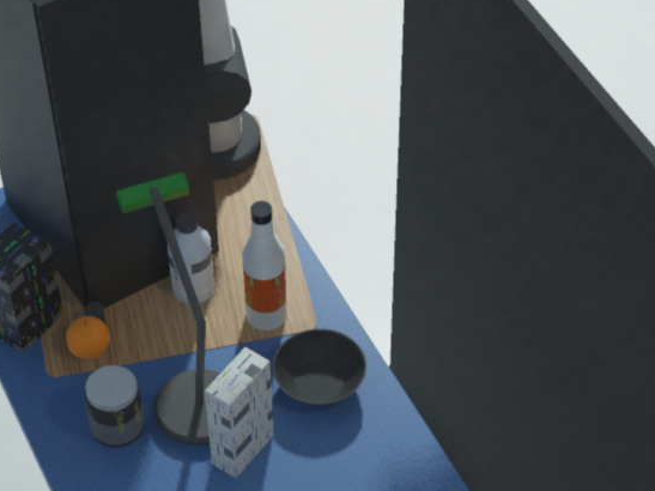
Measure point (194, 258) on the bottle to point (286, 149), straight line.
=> 1.61 meters
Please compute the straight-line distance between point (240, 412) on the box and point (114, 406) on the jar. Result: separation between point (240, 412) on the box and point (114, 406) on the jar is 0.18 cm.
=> Roughly 0.18 meters. The 0.18 cm figure must have the wrong number or unit.
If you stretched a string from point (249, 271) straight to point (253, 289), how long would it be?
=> 0.04 meters
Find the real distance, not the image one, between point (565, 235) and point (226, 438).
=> 0.63 meters
